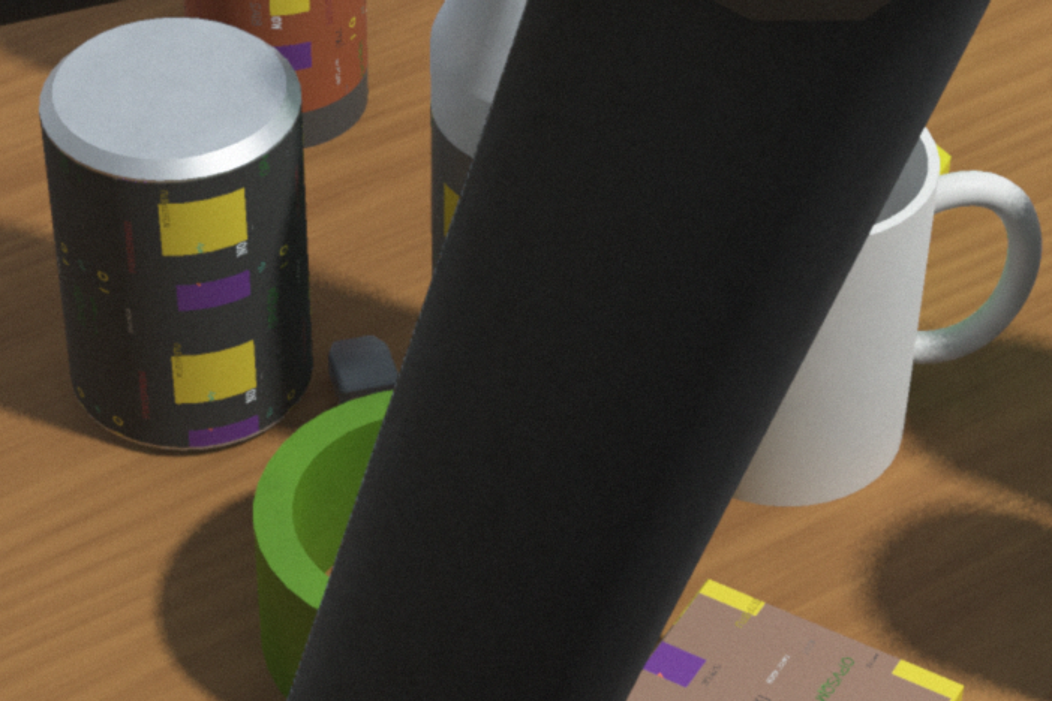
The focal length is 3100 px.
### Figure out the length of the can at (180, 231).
13 centimetres.

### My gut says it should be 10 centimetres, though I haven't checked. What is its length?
13 centimetres.

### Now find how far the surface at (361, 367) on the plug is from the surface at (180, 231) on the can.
10 centimetres.

